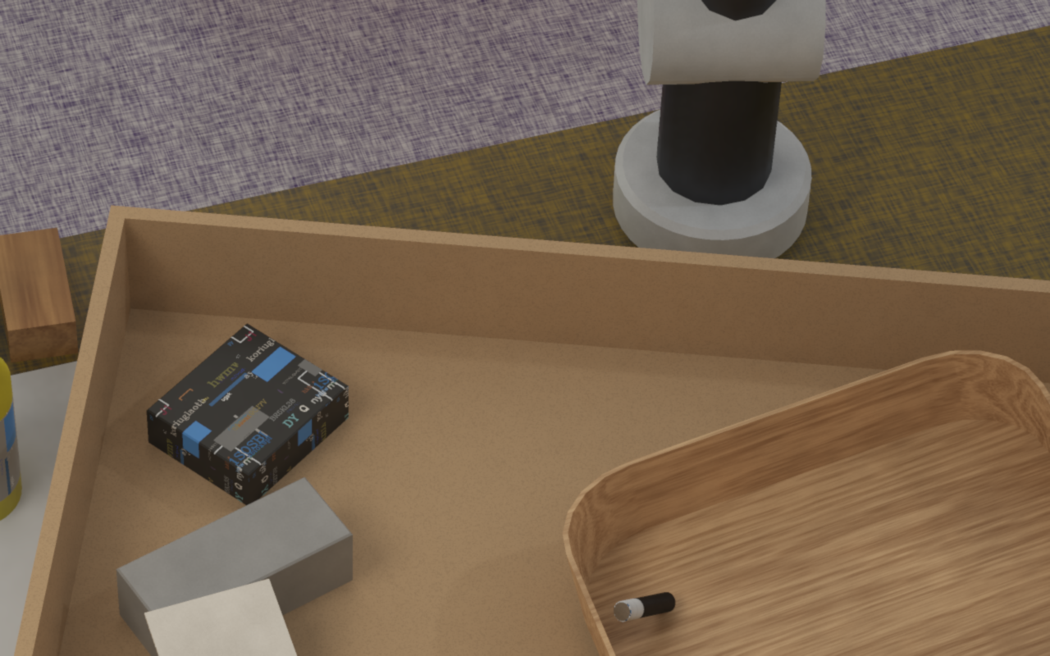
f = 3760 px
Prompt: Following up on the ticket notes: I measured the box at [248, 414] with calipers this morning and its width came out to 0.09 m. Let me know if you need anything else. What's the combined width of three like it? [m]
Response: 0.27 m

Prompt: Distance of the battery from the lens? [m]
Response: 1.96 m

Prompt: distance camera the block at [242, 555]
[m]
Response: 1.98 m

